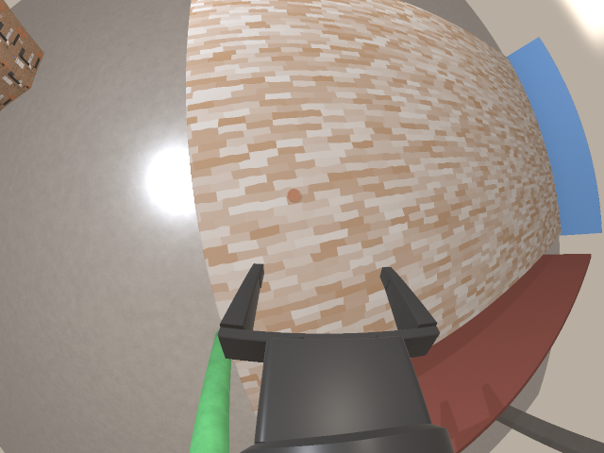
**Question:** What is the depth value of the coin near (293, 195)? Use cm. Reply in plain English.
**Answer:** Approximately 38.3 centimetres.

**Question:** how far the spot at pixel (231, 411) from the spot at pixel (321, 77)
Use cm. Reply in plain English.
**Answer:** About 153.2 centimetres apart.

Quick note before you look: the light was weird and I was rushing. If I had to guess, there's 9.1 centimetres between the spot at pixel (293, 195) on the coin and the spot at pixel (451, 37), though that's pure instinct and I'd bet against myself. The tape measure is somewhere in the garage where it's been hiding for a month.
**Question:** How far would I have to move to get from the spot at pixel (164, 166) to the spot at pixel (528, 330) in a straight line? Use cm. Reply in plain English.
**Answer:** approx 163.6 centimetres

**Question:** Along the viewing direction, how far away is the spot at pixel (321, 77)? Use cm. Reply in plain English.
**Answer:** It's about 41.6 centimetres away.

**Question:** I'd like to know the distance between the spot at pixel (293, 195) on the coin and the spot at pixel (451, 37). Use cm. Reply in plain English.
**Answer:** My estimate is 94.4 centimetres.

